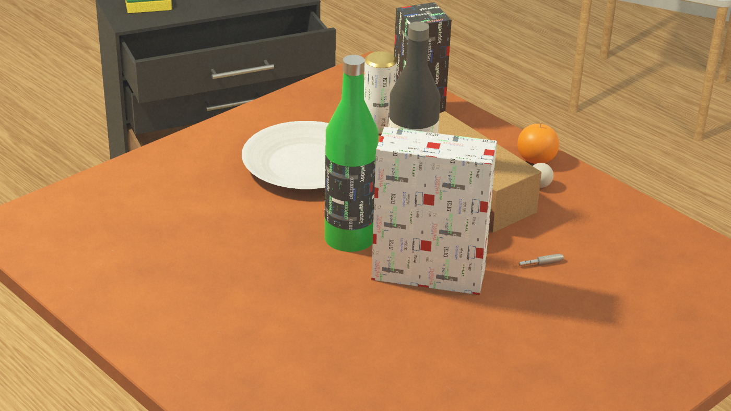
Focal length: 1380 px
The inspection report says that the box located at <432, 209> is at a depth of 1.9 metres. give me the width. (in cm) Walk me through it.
Depth = 190.0 cm (given)
Opposite edges: (374, 205), (490, 216)
Size in the image = sqrt((490 - 374)^2 + (216 - 205)^2) = 117 px
Real size = depth * size in the image / focal length = 190.0 * 117 / 1380 = 16.1 cm
